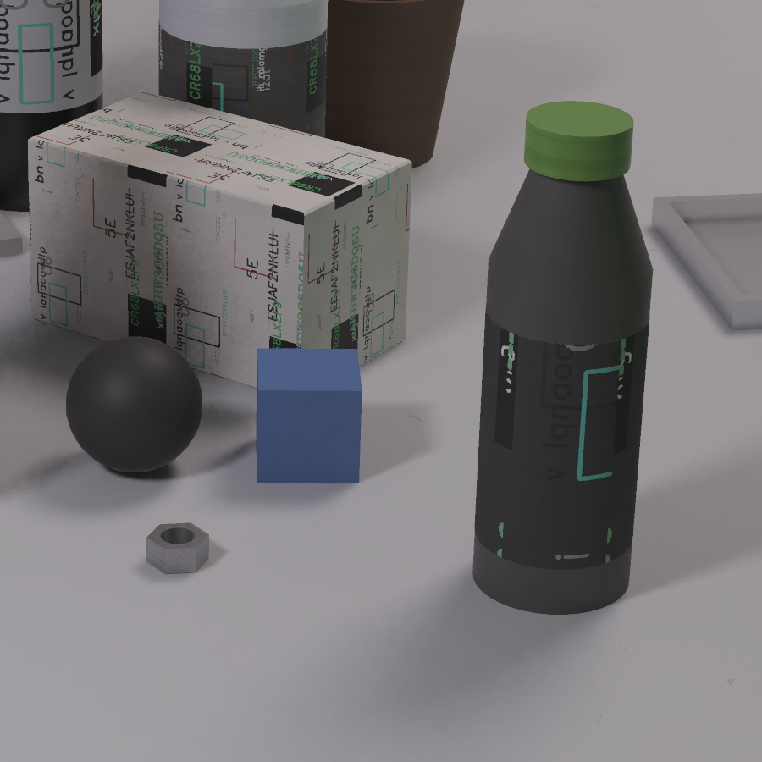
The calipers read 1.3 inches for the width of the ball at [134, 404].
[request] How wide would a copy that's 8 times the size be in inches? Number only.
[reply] 10.4
